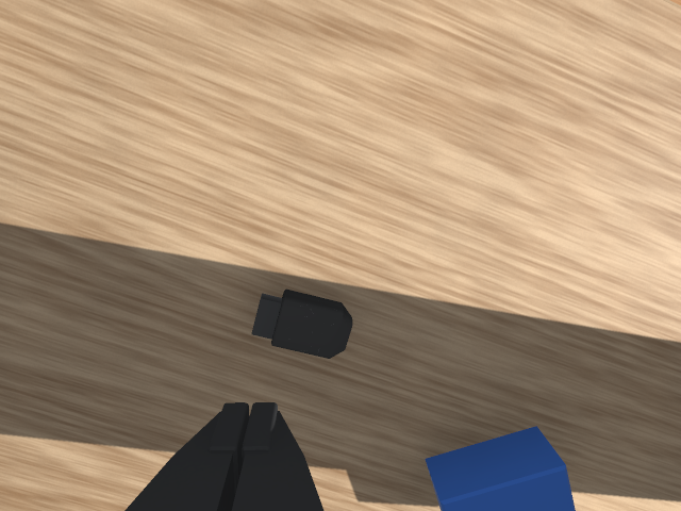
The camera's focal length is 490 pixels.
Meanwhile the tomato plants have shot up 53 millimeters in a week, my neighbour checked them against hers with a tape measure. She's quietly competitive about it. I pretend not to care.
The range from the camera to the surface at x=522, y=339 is 239 millimeters.
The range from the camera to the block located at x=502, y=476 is 228 millimeters.
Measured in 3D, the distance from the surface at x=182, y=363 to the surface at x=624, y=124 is 227 millimeters.
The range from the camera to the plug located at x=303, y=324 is 212 millimeters.
